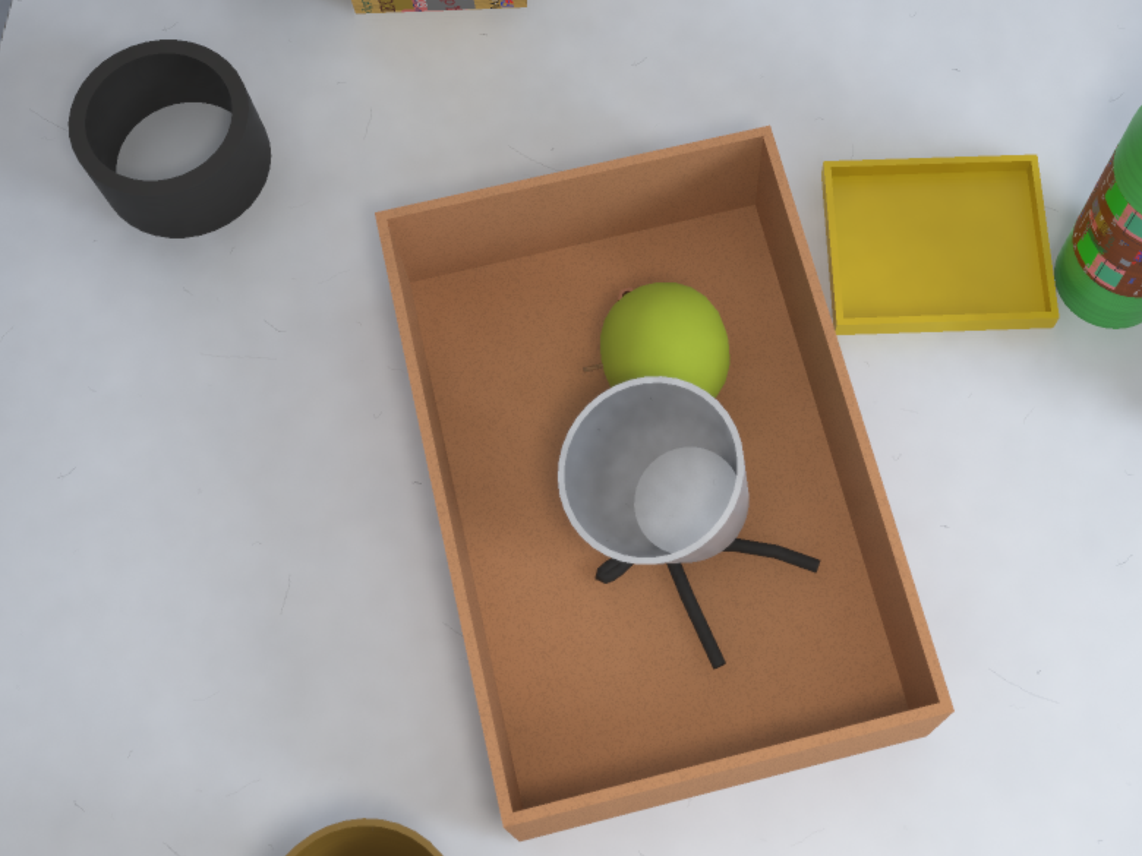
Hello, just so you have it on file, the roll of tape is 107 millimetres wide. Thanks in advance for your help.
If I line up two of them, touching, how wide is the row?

214 millimetres

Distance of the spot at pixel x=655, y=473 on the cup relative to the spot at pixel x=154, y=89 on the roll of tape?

~416 millimetres

